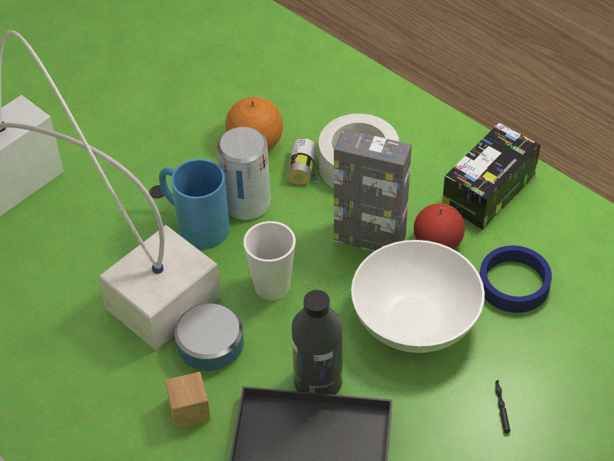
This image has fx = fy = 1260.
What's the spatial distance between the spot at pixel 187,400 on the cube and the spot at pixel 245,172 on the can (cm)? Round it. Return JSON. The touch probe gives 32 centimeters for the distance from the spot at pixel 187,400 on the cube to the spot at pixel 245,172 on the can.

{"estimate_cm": 32}

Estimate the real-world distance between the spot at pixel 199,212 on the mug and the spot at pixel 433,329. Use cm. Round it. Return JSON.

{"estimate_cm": 33}

